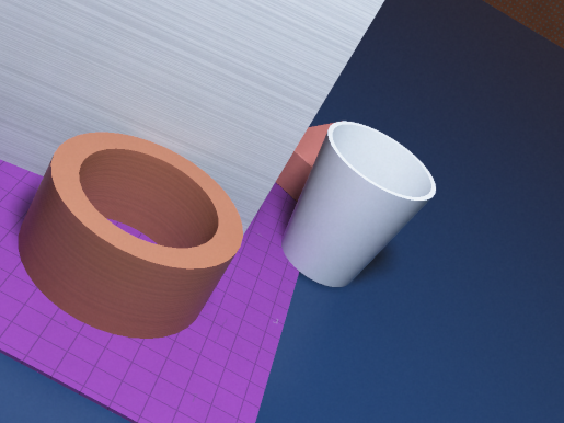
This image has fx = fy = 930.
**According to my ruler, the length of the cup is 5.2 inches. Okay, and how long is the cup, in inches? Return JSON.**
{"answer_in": 5.2}

